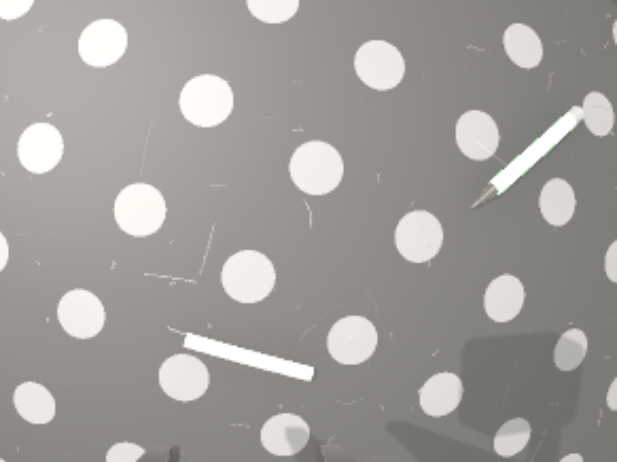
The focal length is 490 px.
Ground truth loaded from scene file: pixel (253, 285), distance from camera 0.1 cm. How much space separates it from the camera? That 0.1 cm doesn't fit this picture. I'd estimate 22.1 cm.
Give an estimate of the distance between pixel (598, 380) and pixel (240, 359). Around 21.1 cm.
